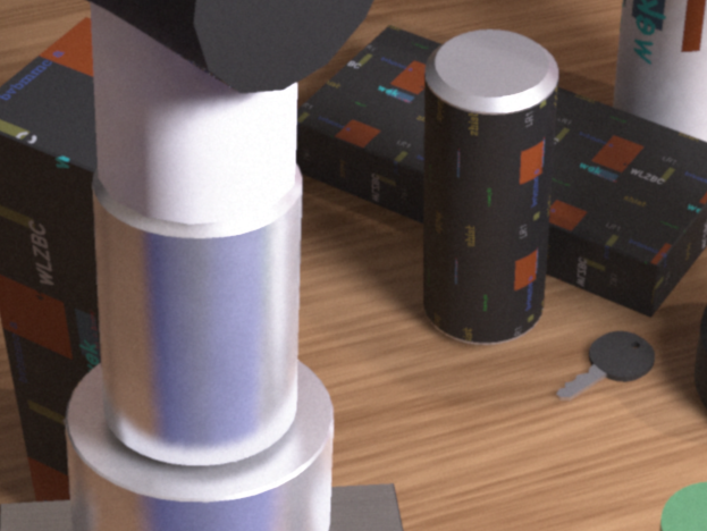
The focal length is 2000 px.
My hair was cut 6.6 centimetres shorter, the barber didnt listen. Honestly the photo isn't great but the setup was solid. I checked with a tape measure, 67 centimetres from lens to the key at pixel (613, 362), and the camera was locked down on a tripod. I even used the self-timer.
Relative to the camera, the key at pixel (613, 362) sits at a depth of 67 centimetres.
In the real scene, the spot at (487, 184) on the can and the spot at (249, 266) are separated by 25.9 centimetres, point to point.
